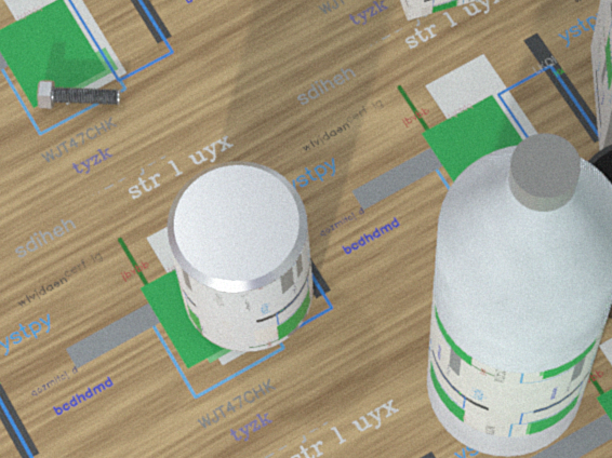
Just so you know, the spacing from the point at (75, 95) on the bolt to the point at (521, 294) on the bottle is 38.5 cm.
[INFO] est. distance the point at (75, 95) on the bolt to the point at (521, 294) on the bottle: 38.5 cm.
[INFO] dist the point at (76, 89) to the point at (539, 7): 27.3 cm.
